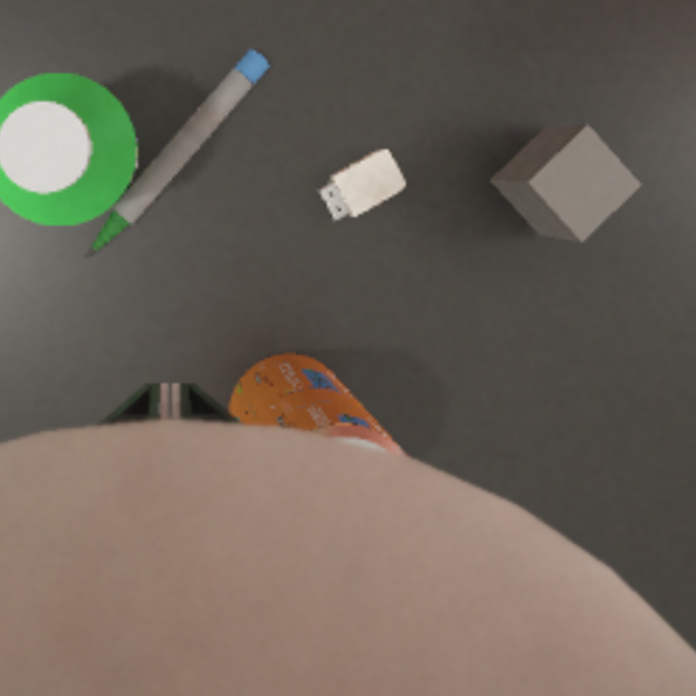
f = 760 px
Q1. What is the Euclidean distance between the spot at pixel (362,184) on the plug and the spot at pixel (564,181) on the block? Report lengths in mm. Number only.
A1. 101

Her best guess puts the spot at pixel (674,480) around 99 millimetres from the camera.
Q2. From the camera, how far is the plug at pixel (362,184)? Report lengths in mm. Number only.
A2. 415

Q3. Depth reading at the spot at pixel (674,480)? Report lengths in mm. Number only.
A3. 516

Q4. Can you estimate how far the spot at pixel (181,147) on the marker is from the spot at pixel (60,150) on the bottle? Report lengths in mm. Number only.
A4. 157

